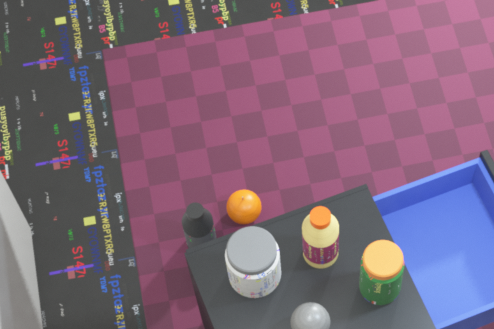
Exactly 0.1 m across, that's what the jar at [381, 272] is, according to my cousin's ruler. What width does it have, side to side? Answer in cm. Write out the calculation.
Actual span = 10.0 cm (from the question)
Answer: 10.0 cm
